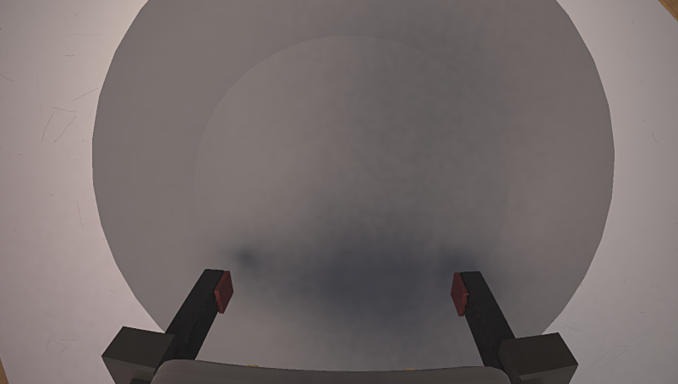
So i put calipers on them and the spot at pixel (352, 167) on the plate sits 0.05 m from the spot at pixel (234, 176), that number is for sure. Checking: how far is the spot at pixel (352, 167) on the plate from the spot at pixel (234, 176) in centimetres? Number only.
5
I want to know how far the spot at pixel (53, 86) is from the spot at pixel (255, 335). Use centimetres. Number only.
16.8
